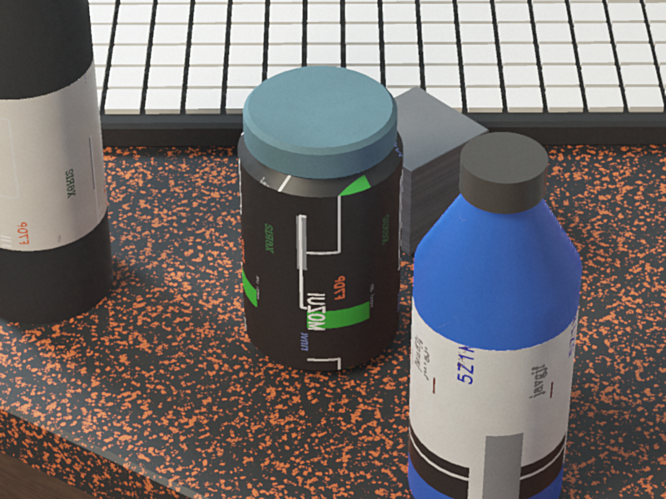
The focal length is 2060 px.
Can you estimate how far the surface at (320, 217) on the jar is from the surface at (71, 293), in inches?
5.3 inches

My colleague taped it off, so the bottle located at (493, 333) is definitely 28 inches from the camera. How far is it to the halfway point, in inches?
14 inches

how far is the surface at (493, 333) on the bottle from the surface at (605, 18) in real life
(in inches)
13.9 inches

